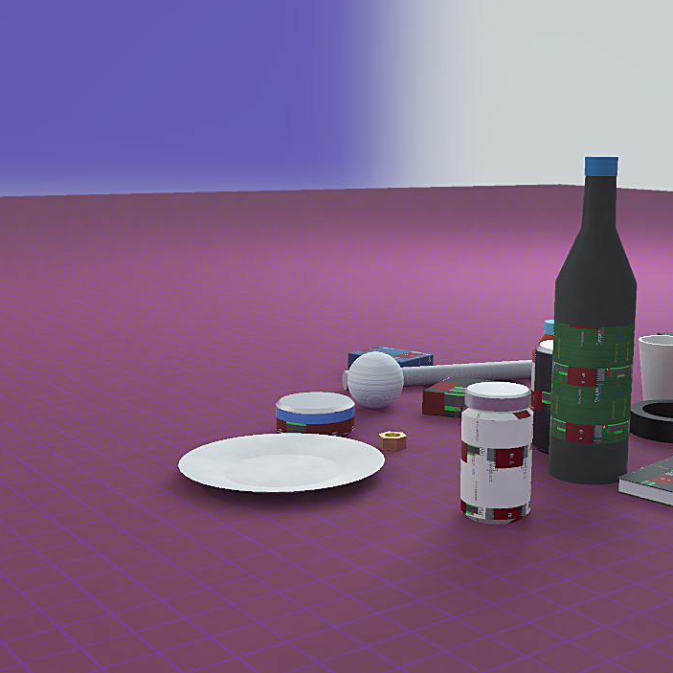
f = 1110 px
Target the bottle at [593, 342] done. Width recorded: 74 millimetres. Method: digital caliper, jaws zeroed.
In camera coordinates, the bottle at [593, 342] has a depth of 1021 millimetres.
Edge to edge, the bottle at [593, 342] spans 74 millimetres.
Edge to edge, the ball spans 65 millimetres.
